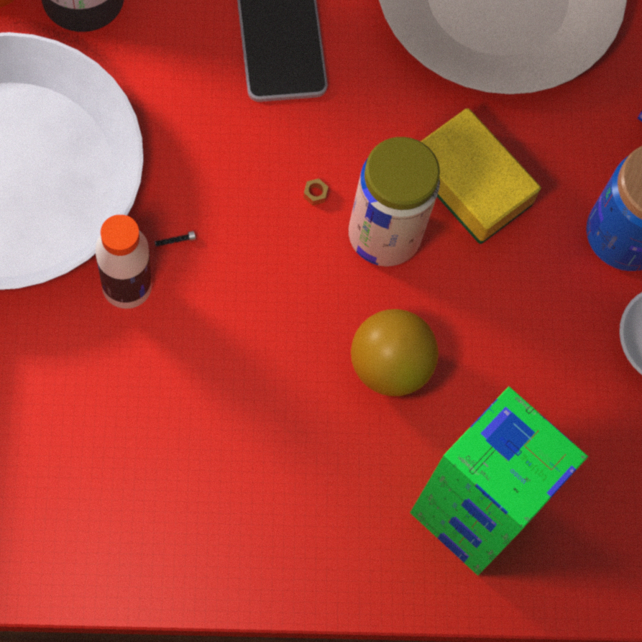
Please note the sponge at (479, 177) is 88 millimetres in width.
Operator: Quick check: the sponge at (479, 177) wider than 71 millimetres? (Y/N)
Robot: Y
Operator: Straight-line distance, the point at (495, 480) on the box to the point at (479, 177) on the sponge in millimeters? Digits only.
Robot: 423
